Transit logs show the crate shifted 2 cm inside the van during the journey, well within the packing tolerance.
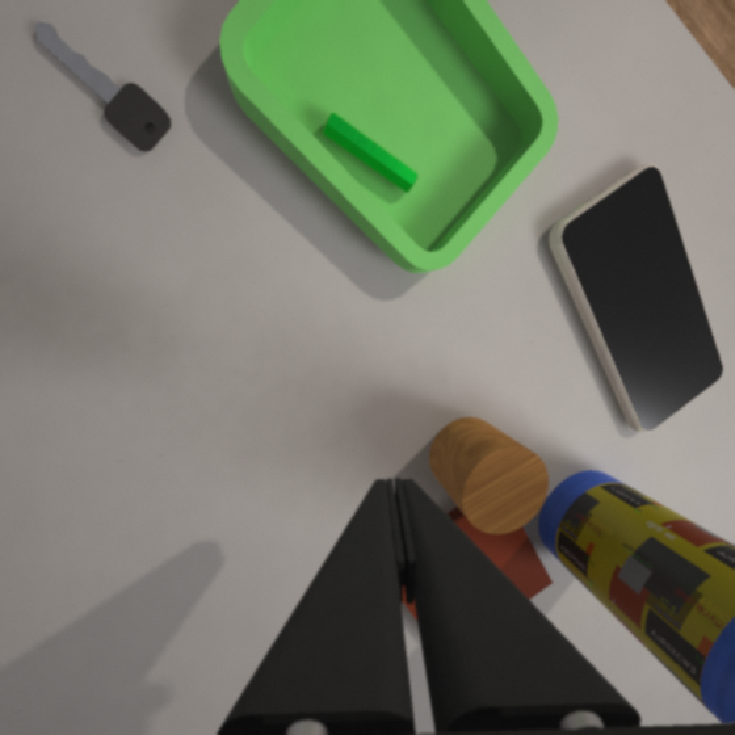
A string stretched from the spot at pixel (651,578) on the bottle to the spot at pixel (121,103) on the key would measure 30 cm.
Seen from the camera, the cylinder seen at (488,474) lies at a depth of 15 cm.
